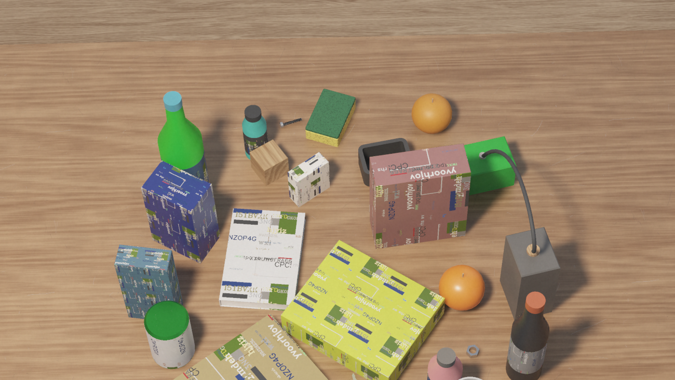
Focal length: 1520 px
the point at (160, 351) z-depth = 2.51 meters
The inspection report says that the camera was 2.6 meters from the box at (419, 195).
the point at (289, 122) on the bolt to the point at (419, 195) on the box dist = 0.38 meters
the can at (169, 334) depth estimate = 2.51 meters
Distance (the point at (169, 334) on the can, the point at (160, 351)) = 0.05 meters
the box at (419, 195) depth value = 2.6 meters
